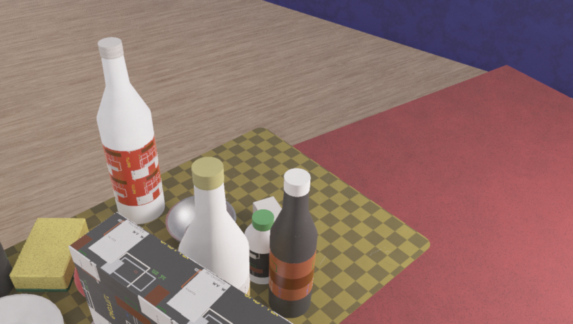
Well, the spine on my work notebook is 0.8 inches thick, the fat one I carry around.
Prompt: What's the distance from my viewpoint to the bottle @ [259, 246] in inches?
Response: 28.1 inches.

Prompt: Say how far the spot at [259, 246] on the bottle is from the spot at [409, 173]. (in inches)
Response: 15 inches.

